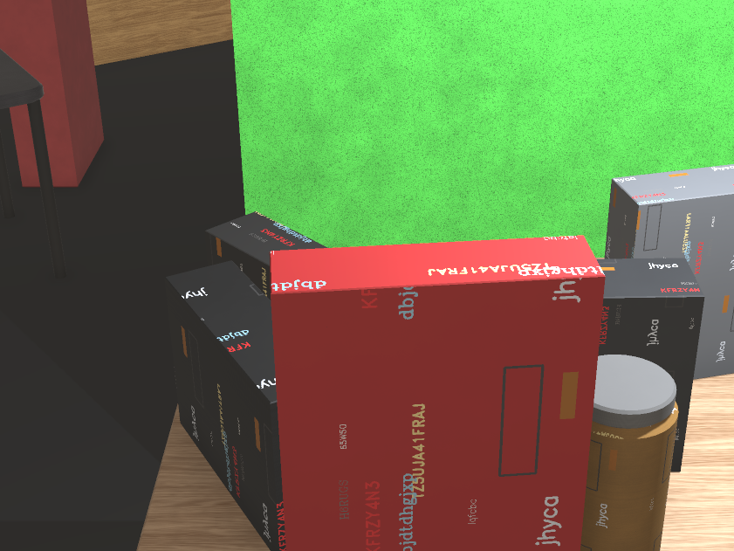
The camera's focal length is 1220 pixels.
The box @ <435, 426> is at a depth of 762 mm.
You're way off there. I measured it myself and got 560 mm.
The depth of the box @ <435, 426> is 560 mm.
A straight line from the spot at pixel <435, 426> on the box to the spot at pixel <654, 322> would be 185 mm long.
